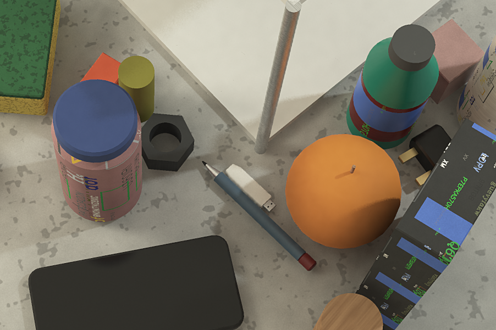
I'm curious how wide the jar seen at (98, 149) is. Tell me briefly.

The true width of the jar seen at (98, 149) is 5.9 cm.

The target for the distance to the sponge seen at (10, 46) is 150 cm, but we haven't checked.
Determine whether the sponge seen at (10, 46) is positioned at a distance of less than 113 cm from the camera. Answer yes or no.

yes

